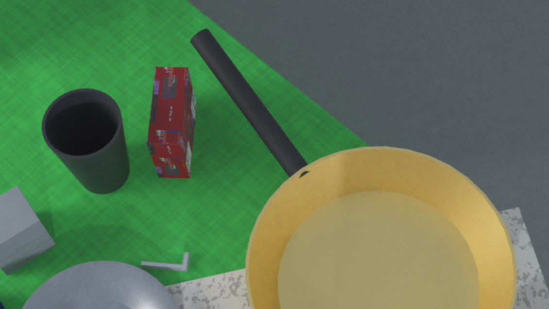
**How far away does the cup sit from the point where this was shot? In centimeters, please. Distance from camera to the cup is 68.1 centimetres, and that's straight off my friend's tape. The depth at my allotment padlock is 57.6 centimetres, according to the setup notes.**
68.1 centimetres

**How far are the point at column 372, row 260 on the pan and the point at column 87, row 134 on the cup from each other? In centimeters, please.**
21.6 centimetres

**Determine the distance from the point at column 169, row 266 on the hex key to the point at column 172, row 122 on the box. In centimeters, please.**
9.7 centimetres

